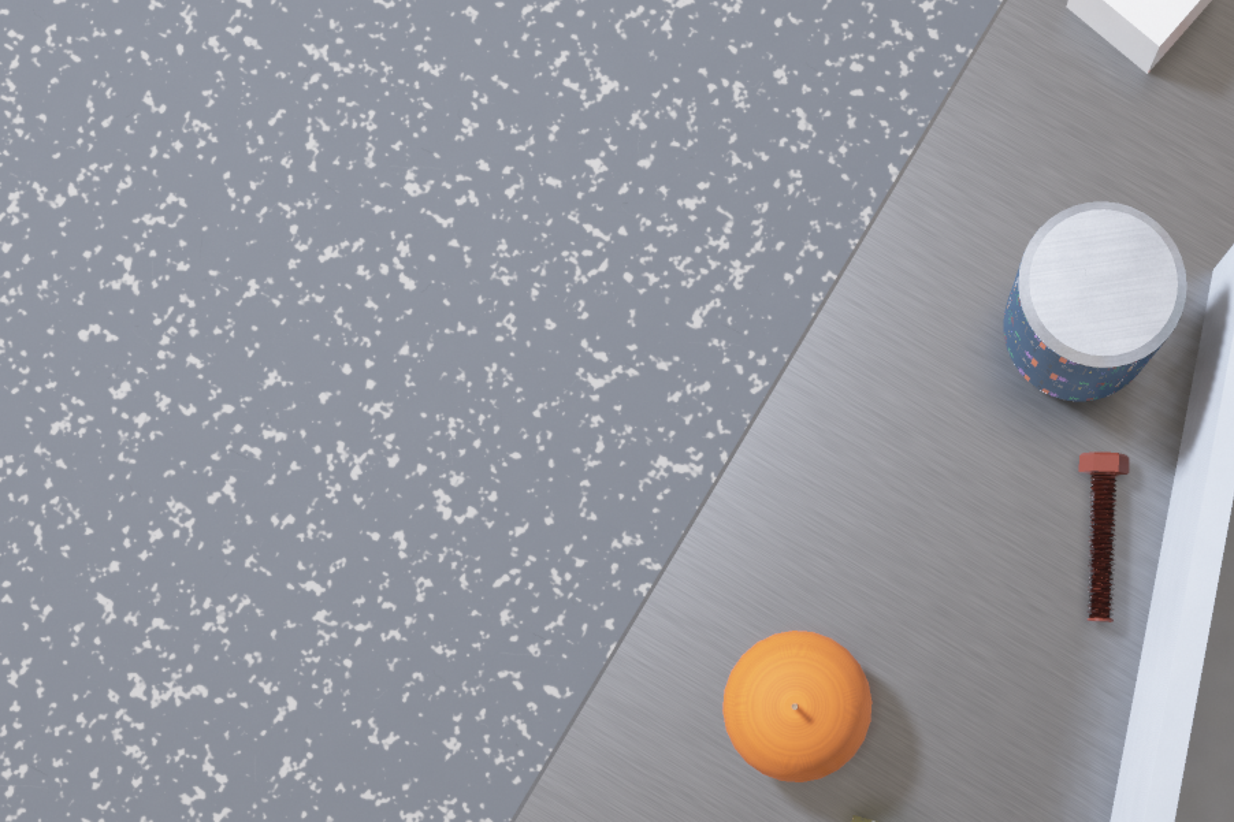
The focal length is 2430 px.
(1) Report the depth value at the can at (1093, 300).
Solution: 94.7 cm.
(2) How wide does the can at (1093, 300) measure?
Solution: 6.4 cm.
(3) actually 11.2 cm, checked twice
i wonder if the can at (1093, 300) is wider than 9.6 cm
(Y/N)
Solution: Y.
